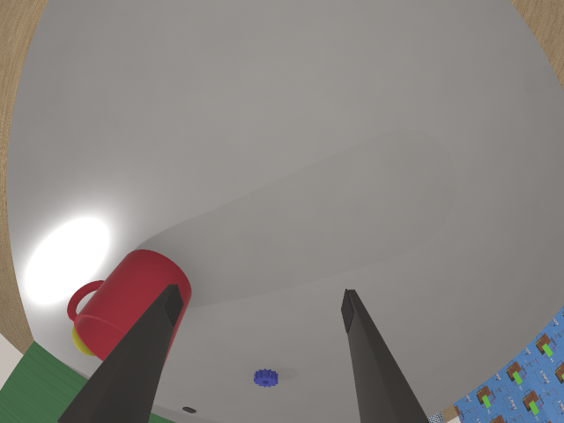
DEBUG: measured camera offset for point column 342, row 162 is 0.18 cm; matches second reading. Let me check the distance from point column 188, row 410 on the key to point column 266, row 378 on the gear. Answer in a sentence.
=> They're about 0.268 m apart.
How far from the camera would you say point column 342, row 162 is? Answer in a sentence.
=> I think there's been a mix-up: it looks like 0.184 m, not 0.18 cm.
